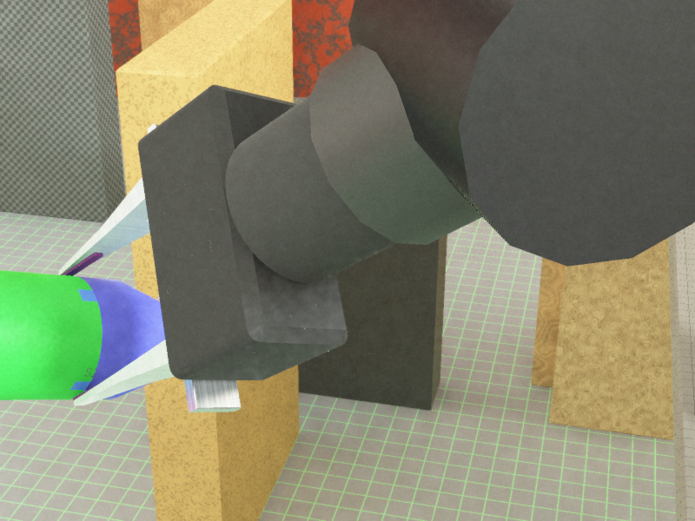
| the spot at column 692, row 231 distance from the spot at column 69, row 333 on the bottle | 25.7 inches |
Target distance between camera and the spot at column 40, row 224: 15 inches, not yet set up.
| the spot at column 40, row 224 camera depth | 112.1 inches |
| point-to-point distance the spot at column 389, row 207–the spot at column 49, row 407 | 73.5 inches |
